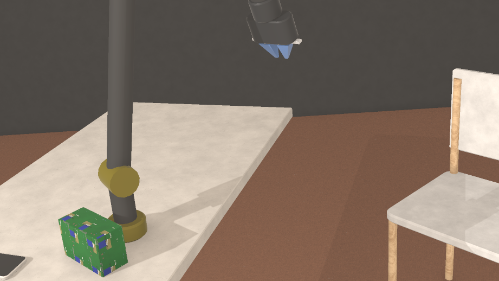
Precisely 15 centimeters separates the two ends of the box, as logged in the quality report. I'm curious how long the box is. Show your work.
Real size ~ 15.0 cm (as stated)
So the length is 15.0 cm.
